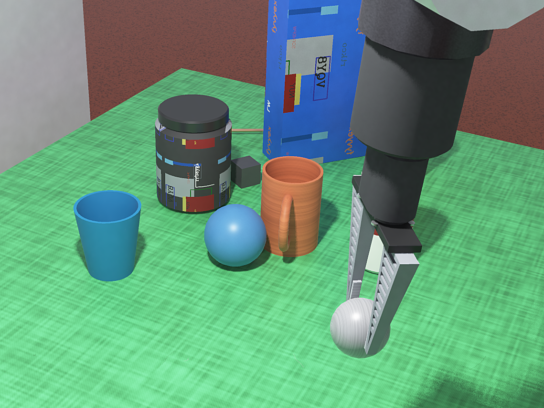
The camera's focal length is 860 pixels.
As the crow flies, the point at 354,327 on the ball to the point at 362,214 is 78 millimeters.
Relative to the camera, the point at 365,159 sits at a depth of 553 millimeters.
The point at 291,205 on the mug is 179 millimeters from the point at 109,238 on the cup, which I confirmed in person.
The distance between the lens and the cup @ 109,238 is 792 millimeters.
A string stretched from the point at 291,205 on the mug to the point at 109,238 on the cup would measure 179 millimeters.
